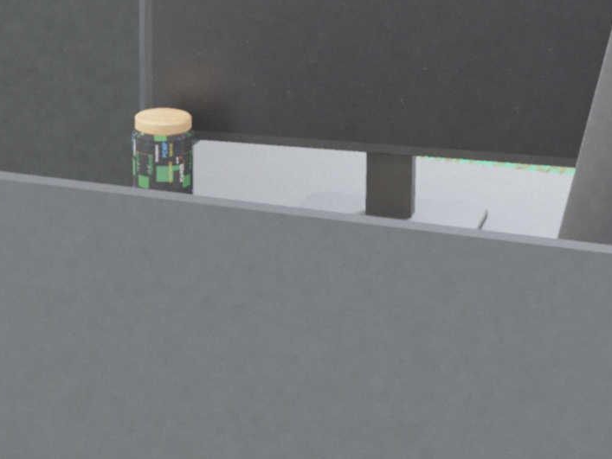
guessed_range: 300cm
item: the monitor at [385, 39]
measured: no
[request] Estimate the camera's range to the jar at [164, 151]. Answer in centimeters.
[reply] 365
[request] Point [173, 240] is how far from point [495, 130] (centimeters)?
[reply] 104
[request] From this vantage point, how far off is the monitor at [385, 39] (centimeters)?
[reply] 366
